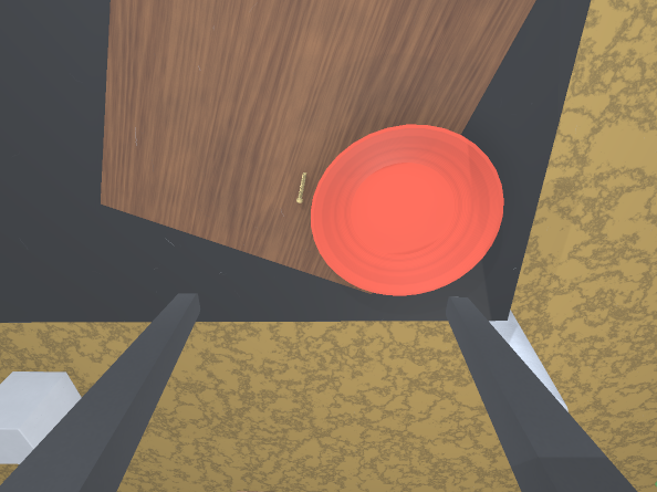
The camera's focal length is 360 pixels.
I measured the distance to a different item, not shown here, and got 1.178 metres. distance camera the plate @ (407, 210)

Maybe 0.359 metres.

